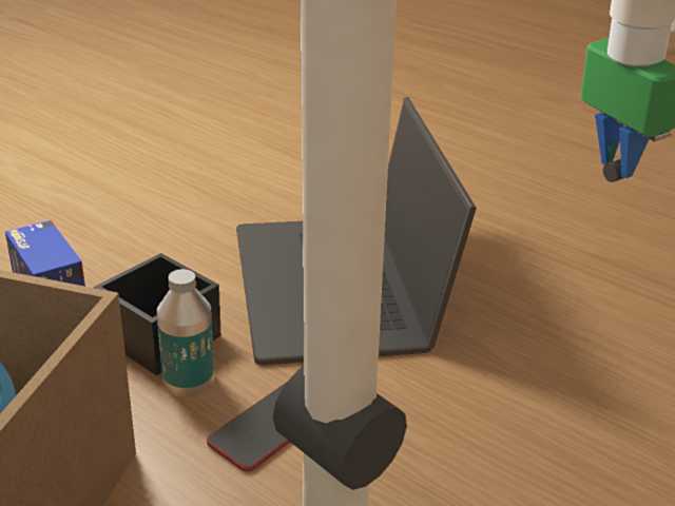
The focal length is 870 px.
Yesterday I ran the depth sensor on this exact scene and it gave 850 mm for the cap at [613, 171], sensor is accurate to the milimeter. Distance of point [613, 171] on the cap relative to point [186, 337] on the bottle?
466 mm

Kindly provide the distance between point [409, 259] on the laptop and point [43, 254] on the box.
462 mm

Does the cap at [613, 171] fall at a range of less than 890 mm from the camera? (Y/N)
Y

